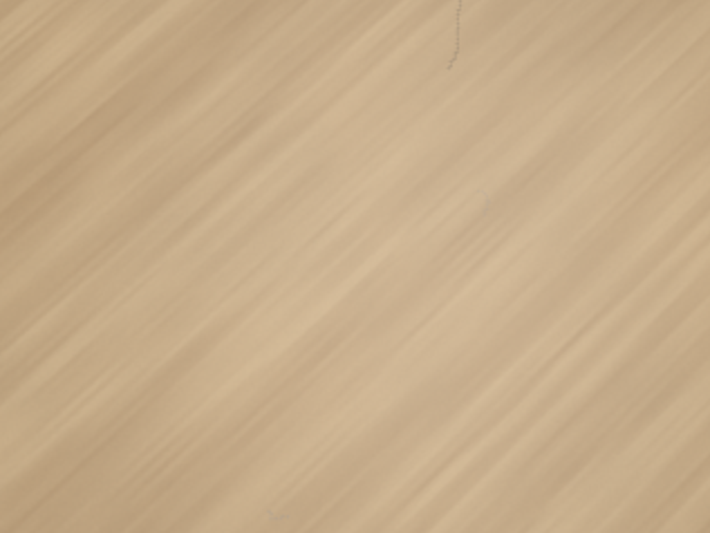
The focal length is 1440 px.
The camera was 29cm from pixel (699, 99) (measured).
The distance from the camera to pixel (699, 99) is 29cm.
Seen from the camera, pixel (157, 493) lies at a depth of 28cm.
